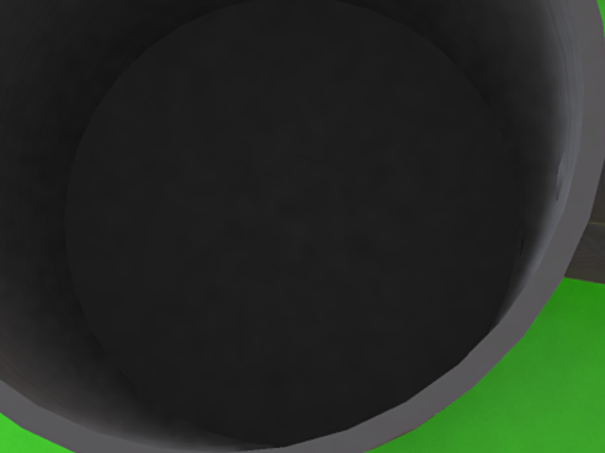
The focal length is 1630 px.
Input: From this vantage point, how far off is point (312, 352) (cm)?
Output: 29.2 centimetres
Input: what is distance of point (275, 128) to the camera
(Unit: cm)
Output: 29.8 centimetres
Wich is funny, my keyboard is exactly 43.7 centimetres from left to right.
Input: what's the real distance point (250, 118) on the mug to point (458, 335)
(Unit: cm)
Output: 5.5 centimetres
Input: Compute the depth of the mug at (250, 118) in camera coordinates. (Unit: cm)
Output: 29.8 centimetres
